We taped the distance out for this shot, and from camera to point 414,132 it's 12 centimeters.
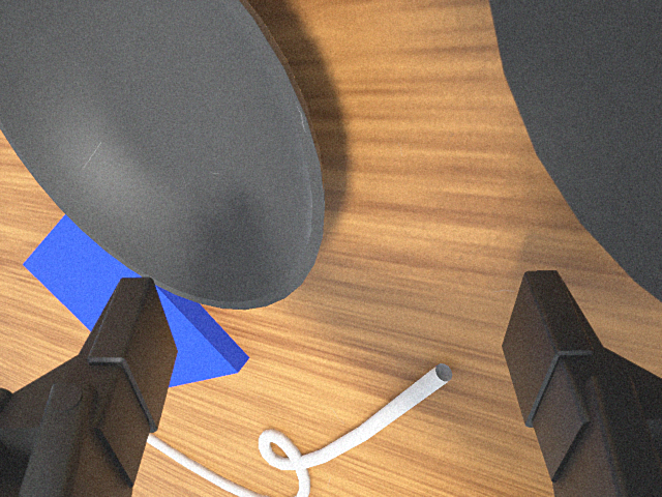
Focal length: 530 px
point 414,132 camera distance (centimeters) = 12
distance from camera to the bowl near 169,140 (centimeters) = 15.7
